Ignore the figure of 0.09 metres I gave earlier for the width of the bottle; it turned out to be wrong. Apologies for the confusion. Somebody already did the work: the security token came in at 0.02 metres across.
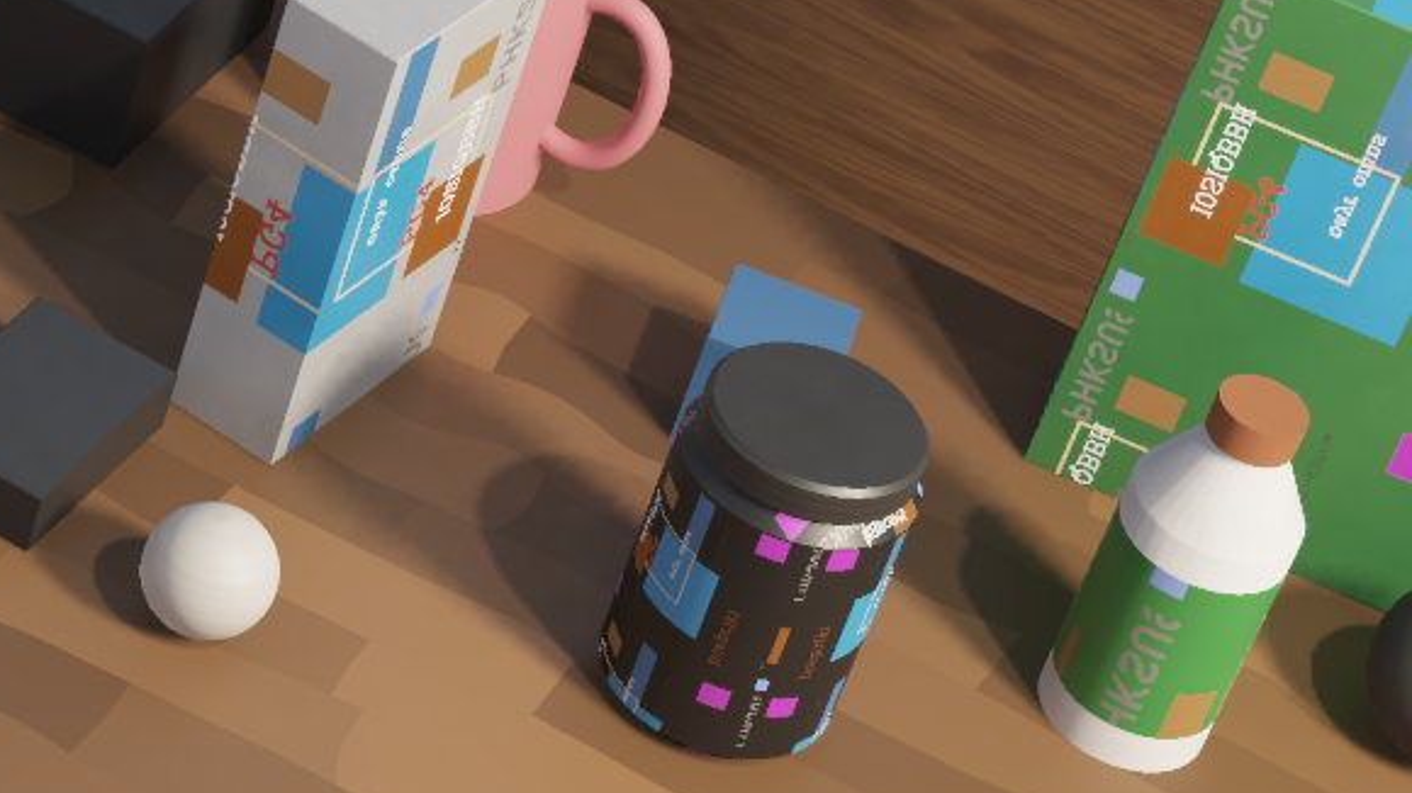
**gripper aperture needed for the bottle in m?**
0.06 metres

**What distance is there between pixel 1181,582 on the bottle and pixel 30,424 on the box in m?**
0.37 metres

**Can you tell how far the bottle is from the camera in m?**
1.61 metres

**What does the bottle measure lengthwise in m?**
0.14 metres

